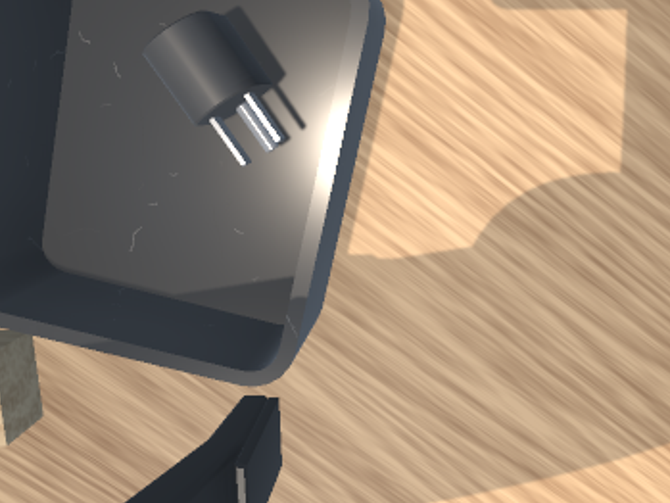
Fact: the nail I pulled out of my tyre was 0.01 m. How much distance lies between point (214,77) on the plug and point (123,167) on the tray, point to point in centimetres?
Roughly 6.4 cm.
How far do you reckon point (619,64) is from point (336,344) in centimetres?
My estimate is 13.6 cm.
